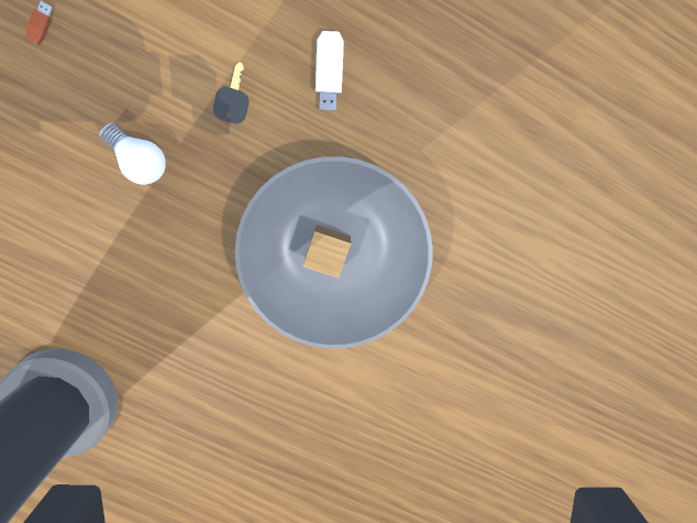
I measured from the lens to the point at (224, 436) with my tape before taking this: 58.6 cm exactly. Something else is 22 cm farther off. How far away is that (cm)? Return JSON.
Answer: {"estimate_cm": 80.6}
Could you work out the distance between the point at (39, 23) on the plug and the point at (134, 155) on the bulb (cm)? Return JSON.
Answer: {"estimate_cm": 15.2}
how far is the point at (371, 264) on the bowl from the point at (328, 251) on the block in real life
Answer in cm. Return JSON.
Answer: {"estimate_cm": 6.3}
